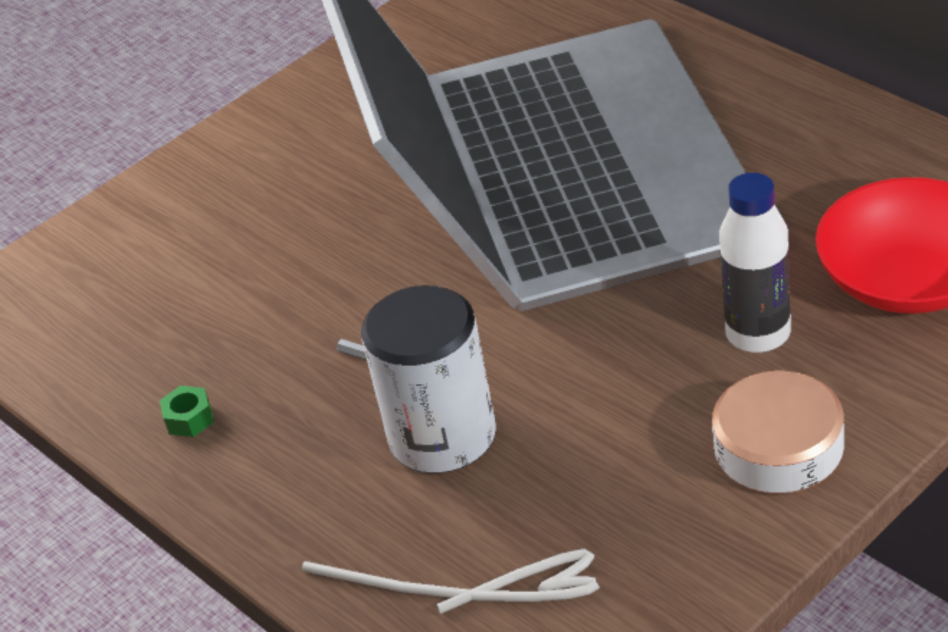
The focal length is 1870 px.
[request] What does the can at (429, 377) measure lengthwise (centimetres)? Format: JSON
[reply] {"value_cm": 12.5}
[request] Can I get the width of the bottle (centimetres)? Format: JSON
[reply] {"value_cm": 4.4}
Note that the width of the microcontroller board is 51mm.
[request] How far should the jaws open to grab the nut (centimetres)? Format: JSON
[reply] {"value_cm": 3.1}
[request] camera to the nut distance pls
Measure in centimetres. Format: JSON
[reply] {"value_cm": 132}
